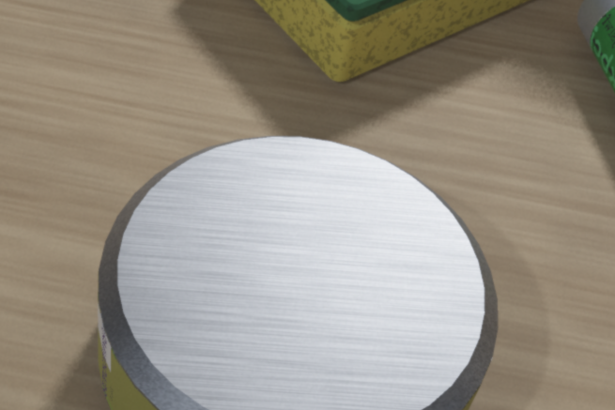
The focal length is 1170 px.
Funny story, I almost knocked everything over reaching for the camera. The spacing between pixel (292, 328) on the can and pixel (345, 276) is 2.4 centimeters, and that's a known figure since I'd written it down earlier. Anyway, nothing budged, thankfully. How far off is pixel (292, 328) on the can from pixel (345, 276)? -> 2.4 centimeters
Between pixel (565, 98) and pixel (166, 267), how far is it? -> 19.9 centimeters
